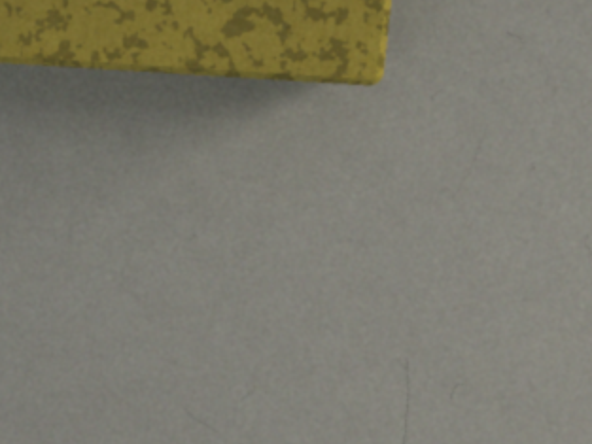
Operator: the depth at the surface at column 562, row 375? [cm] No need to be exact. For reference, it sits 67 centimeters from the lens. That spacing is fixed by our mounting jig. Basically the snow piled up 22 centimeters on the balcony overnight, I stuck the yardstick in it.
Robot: 67 centimeters
